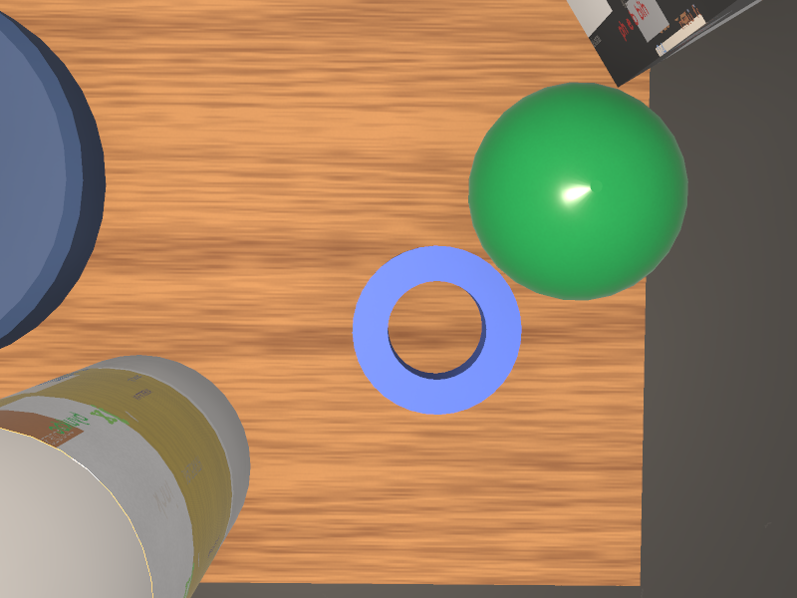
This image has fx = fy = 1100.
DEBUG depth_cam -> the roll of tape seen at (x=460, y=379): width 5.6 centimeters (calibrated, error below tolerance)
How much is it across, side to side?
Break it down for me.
Real size = 5.6 cm (as stated)
No estimate is needed, so the answer is 5.6 cm.
